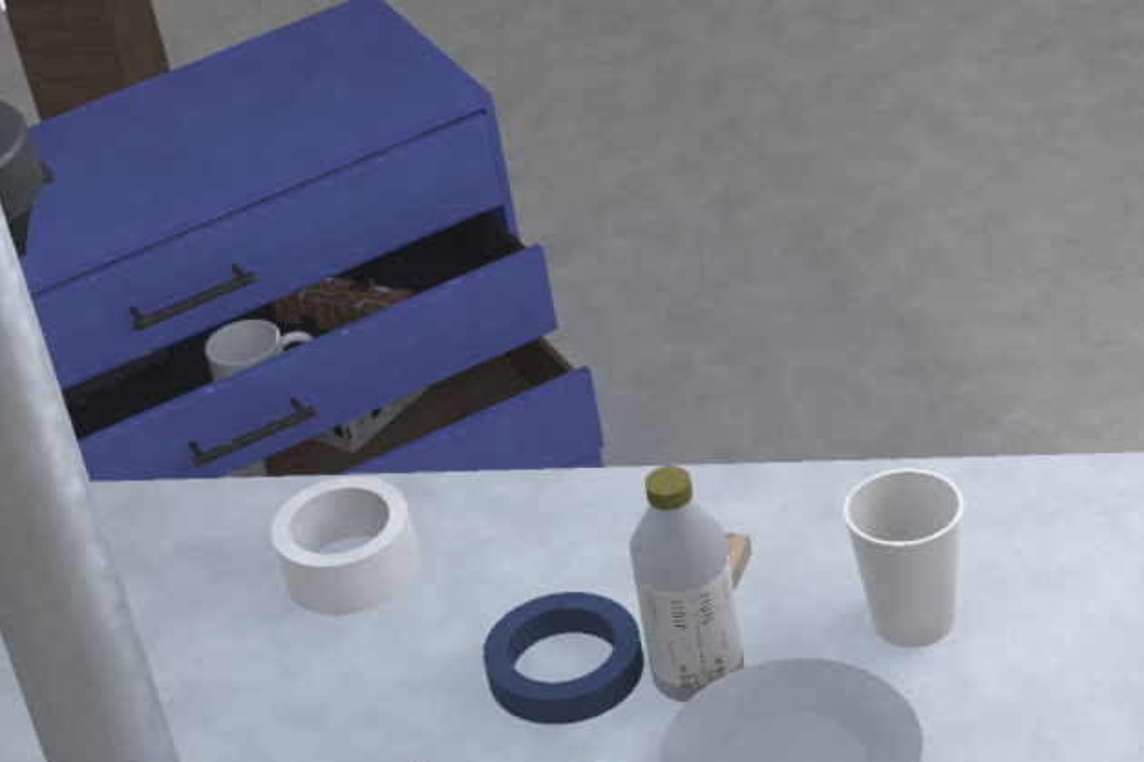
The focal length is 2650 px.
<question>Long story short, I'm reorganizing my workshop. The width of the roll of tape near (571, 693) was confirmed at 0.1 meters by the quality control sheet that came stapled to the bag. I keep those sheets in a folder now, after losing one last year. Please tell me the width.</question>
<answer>It's 0.1 meters.</answer>
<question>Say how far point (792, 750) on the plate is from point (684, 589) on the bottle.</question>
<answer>It comes to 0.12 meters.</answer>
